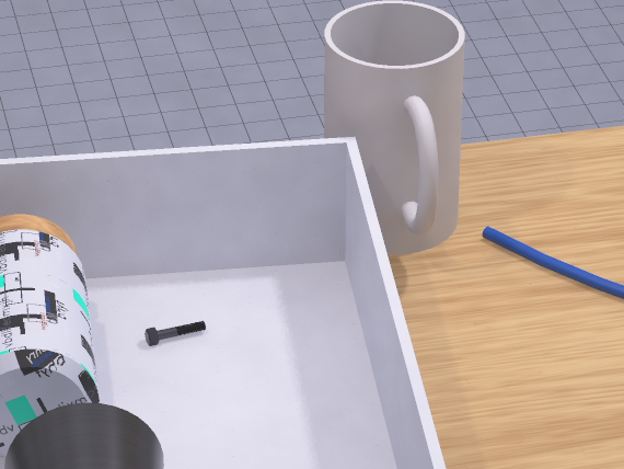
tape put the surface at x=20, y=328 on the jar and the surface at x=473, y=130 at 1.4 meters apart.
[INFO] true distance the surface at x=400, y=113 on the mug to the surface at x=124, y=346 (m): 0.17
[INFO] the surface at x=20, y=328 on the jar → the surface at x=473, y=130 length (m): 1.4
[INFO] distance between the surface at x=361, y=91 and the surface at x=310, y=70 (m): 1.35
